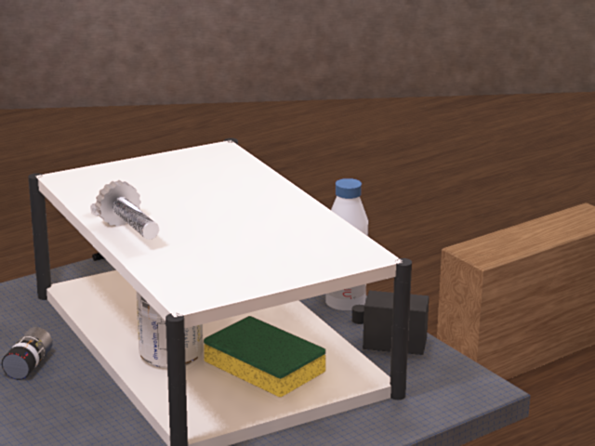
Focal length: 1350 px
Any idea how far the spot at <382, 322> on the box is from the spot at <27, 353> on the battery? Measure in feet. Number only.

1.3

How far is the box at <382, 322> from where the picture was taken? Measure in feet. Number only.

4.9

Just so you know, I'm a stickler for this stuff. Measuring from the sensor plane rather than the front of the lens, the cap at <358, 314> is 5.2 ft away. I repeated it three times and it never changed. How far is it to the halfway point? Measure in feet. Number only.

2.6

